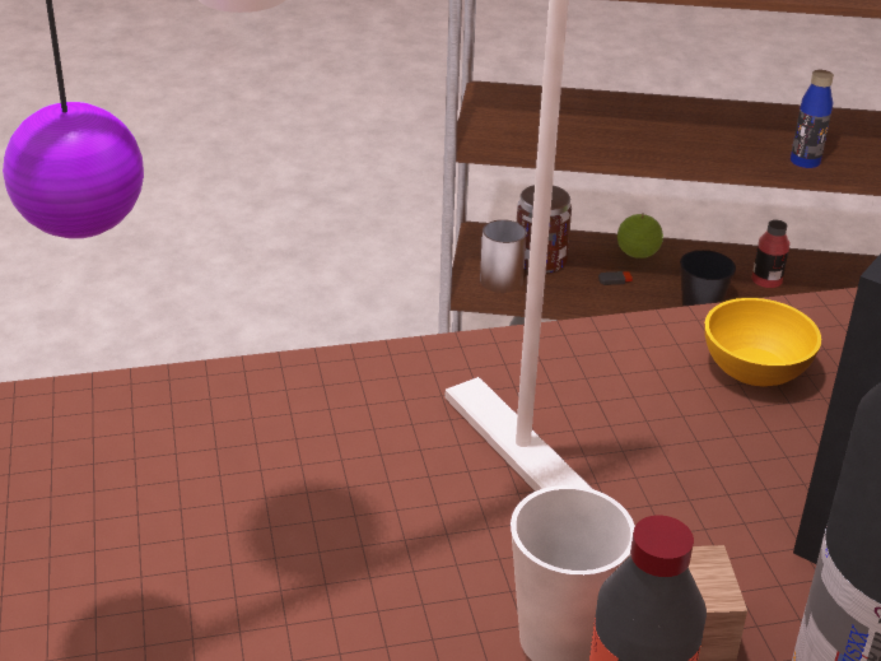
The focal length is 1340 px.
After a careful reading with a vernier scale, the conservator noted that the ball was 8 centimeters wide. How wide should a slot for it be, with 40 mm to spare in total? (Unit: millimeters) 120 mm
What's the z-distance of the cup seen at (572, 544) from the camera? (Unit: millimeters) 1001 mm
